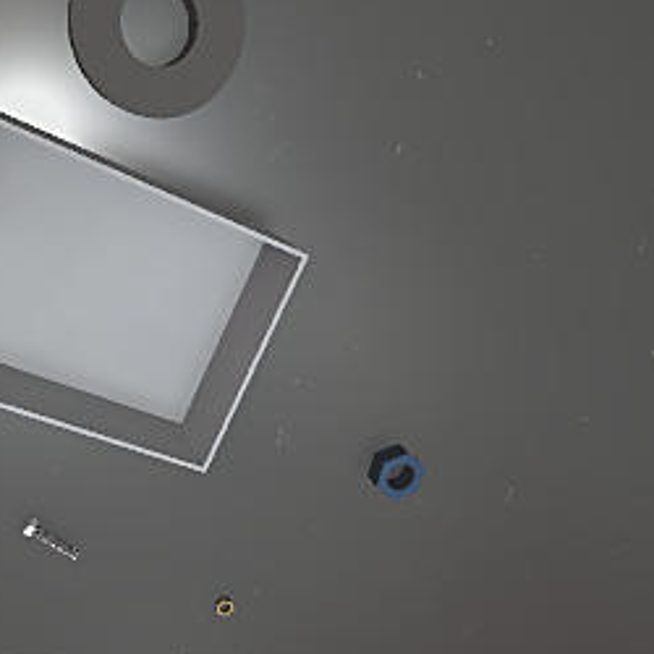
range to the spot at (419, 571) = 510 mm
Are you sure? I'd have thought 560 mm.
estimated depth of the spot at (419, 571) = 510 mm
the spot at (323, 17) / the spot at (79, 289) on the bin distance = 161 mm
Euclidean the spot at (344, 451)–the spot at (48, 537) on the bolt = 169 mm
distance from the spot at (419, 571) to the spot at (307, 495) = 98 mm
